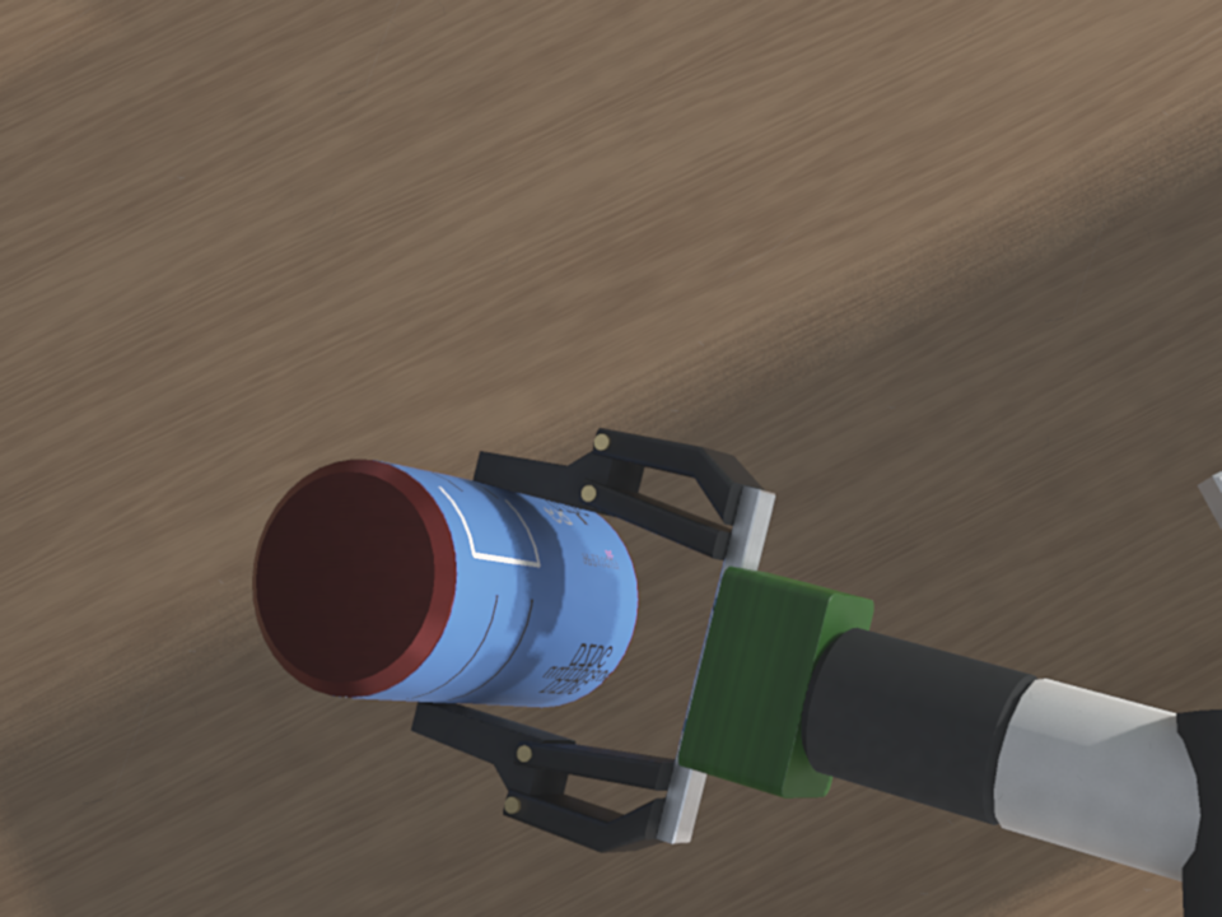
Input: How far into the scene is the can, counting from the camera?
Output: 26.6 inches
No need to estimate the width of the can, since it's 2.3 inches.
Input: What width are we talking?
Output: 2.3 inches
